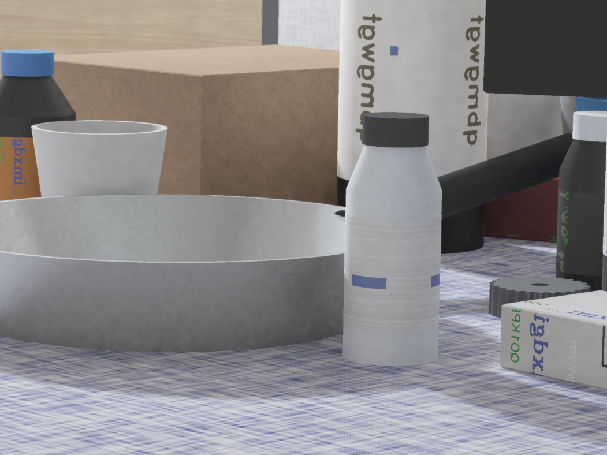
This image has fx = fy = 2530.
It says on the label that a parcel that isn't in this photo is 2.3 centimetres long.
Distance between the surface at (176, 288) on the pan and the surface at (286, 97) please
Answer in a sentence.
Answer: A straight line from the surface at (176, 288) on the pan to the surface at (286, 97) would be 44 centimetres long.
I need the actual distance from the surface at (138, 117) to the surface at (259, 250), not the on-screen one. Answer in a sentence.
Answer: The surface at (138, 117) and the surface at (259, 250) are 24 centimetres apart.
